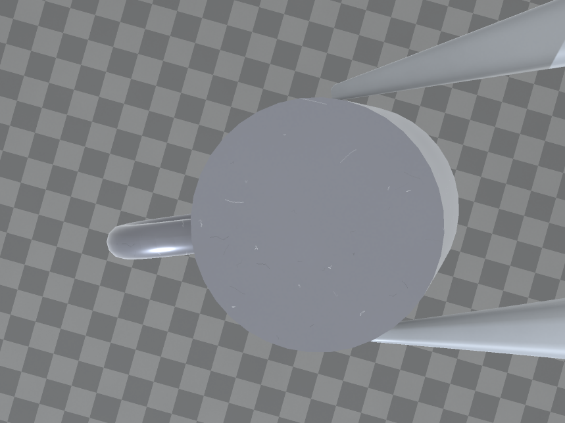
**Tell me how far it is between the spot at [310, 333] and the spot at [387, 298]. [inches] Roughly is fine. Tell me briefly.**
About 1 in apart.

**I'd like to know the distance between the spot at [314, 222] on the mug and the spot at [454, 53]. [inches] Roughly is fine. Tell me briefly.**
approx 3 in

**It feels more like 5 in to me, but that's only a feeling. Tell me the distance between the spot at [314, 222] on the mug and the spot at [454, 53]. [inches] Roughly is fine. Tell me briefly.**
Estimated: 3 in.

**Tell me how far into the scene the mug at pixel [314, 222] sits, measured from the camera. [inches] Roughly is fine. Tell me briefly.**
Somewhere near 15 in.

